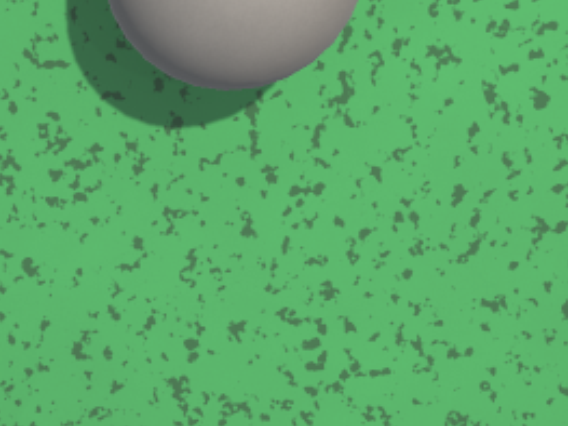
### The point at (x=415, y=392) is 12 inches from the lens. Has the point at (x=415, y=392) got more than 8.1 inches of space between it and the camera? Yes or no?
yes

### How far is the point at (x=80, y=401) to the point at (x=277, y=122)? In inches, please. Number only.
3.3

